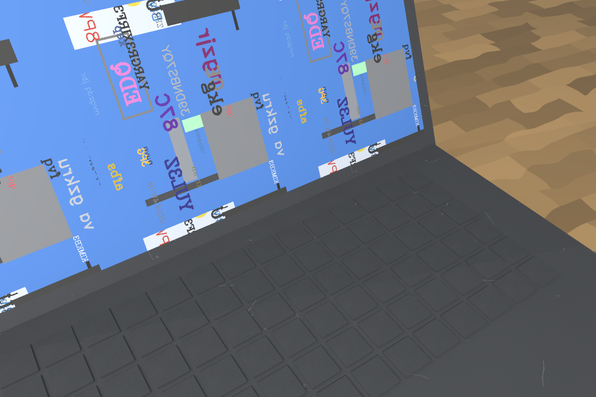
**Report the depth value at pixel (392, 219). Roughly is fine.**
32 centimetres or so.

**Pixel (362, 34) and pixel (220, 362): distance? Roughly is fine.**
21 centimetres

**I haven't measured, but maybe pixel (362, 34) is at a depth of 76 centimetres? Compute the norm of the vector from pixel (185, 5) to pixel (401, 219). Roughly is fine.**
About 17 centimetres, straight-line.

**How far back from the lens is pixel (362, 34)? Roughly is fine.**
I'd say 34 centimetres.

